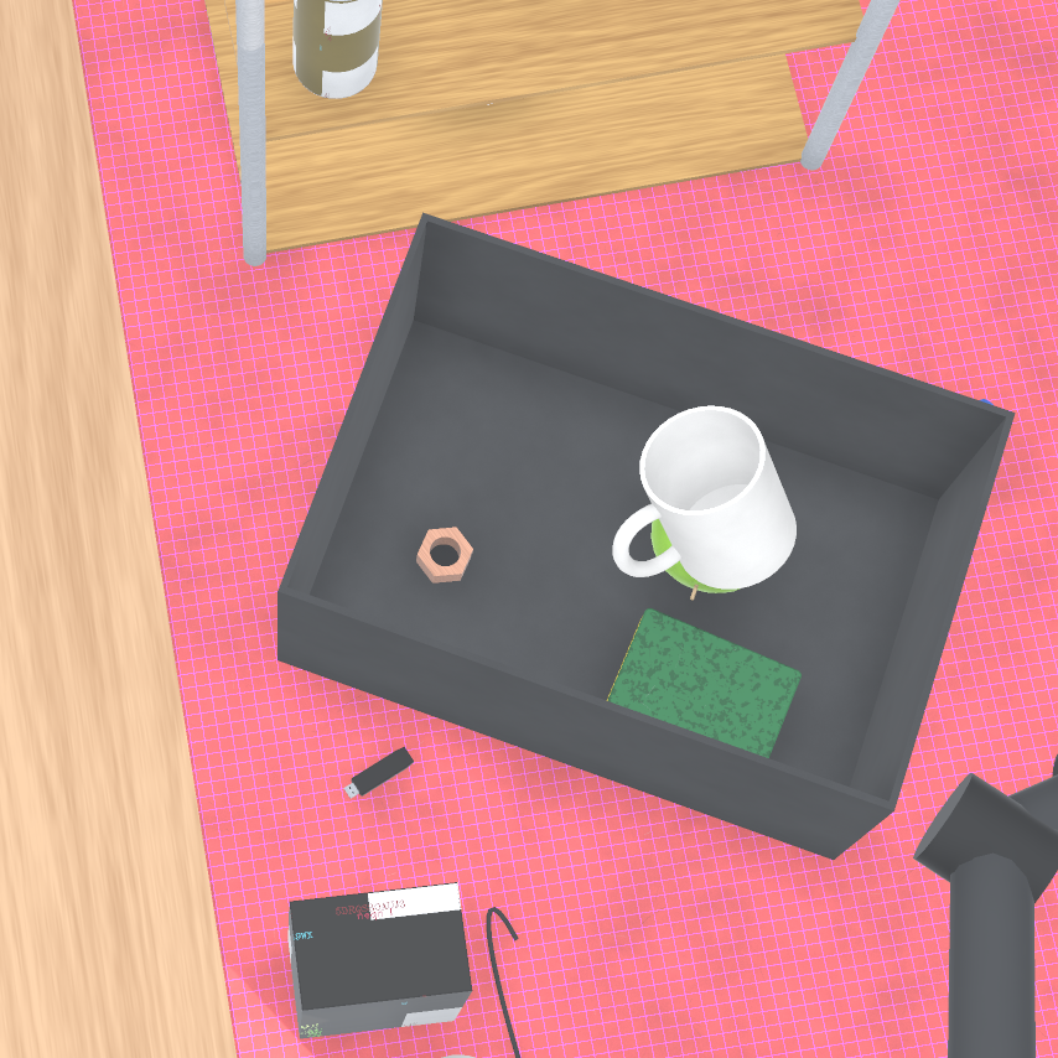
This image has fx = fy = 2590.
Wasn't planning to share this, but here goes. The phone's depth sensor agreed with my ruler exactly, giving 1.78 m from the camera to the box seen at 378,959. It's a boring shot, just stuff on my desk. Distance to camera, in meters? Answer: 1.78 m
